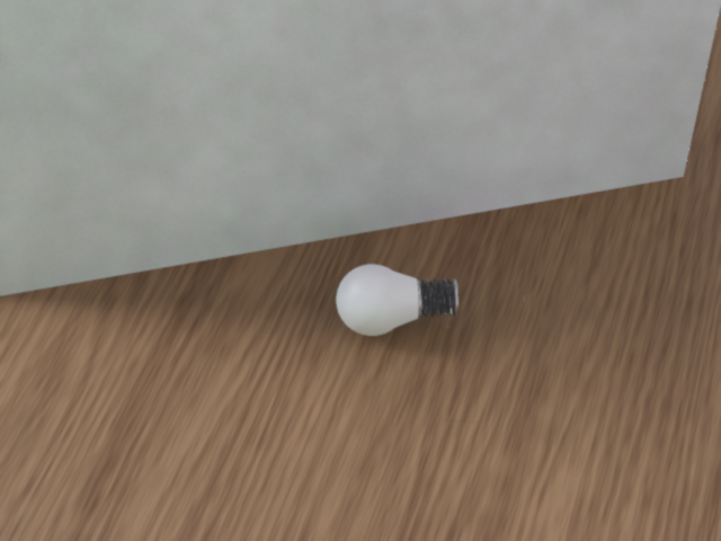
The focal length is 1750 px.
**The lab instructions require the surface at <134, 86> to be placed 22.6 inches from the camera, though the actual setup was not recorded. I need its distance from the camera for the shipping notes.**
It's about 19.3 inches away.

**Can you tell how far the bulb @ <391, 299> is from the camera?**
It's about 20.2 inches away.

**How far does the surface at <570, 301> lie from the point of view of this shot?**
About 21.2 inches.

